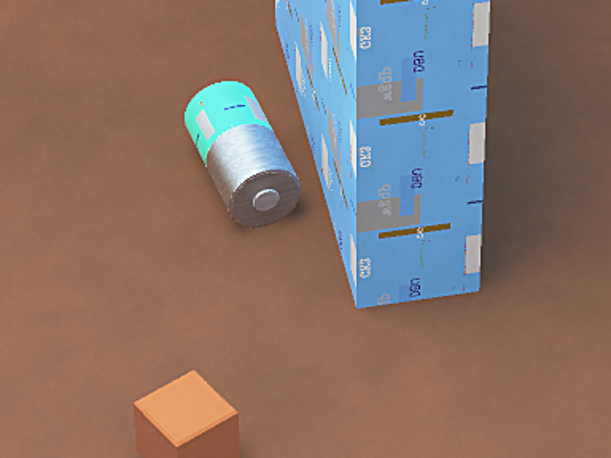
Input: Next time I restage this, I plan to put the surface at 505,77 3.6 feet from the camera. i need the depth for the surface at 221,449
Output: 4 feet
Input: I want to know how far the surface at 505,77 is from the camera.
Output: 4.6 feet
